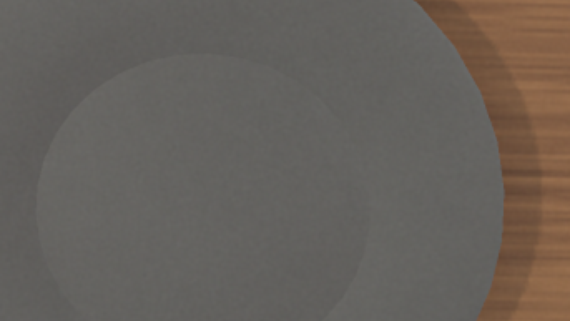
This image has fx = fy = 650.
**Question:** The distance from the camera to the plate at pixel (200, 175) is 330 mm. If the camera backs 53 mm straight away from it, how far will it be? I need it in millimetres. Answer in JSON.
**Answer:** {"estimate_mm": 383}

